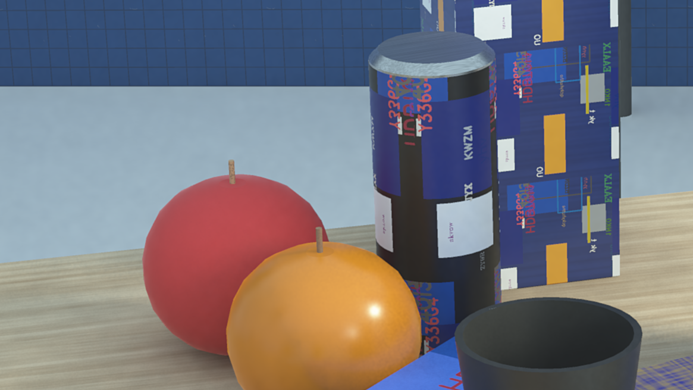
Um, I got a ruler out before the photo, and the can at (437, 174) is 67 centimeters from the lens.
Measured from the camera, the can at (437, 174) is 67 centimeters away.
